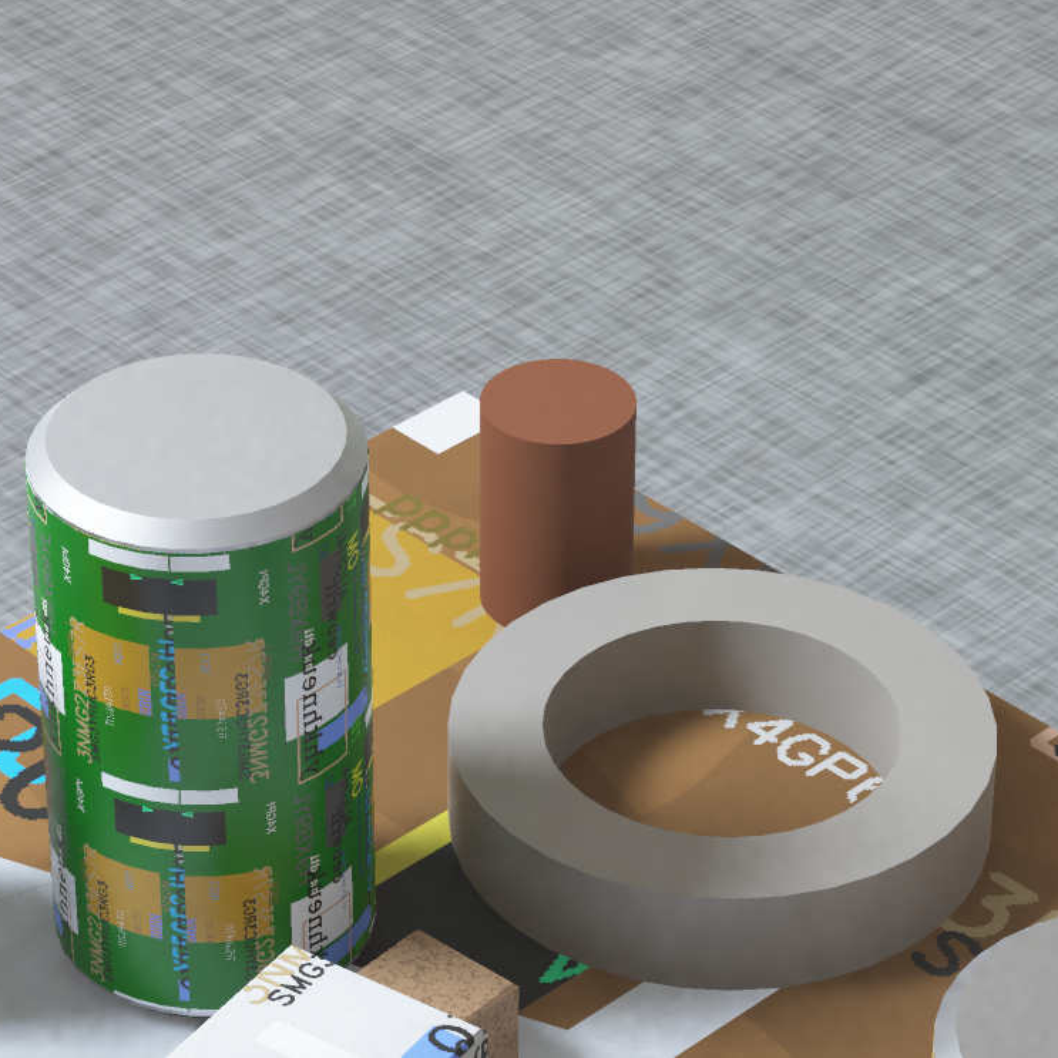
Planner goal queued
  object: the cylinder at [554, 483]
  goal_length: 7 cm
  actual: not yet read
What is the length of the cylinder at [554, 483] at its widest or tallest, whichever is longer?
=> 5.3 cm
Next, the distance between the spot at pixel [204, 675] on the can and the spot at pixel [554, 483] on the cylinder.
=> 16.1 cm
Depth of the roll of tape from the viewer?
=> 96.5 cm
